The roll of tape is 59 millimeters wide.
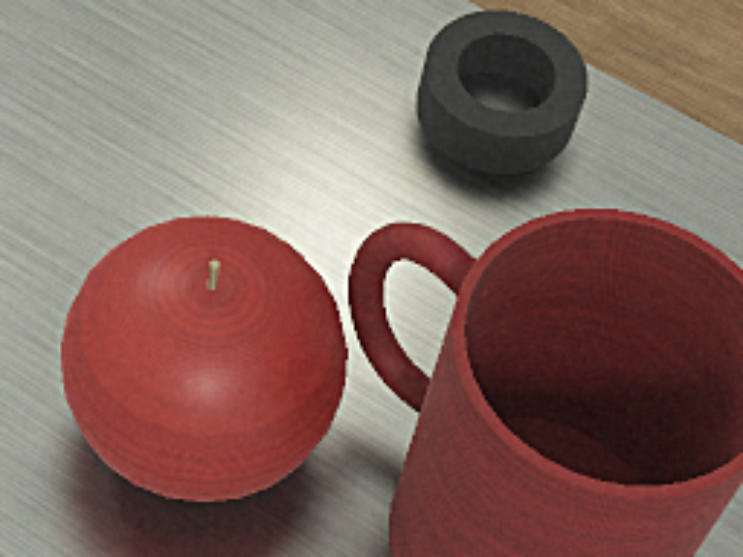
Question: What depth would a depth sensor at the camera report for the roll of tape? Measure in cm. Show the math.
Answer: Real size ≈ 5.9 cm (as stated)
Opposite edges: (421, 72), (579, 111)
Apparent size = √((579 − 421)² + (111 − 72)²) = 163 px
Focal length ≈ 1850 px
Depth = focal length × real size ÷ apparent size = 1850 × 5.9 ÷ 163 = 67.0 cm
